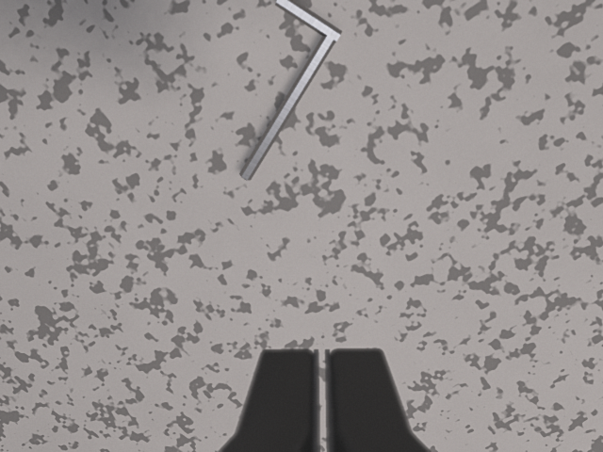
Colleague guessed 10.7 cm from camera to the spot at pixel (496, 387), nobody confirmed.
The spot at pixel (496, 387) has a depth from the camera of 21.1 cm.
